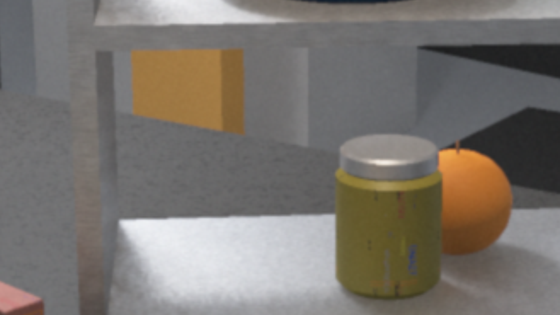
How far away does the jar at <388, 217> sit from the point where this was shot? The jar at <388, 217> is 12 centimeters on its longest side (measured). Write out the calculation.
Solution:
Actual size = 12.0 cm (given)
Opposite edges: (388, 135), (388, 298)
Size in pixels = 298 - 135 = 163 px
Focal length ~ 1620 px
Distance from the camera = focal length * actual size / size in pixels = 1620 * 12.0 / 163 = 119.3 cm
